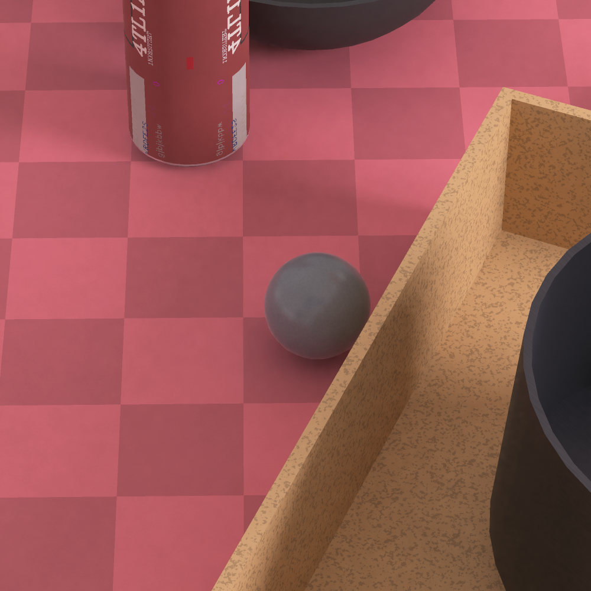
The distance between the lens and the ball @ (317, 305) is 106 centimetres.
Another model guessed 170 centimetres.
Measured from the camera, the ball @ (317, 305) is 106 centimetres away.
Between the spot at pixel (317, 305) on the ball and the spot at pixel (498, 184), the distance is 10 centimetres.
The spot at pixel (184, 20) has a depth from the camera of 111 centimetres.
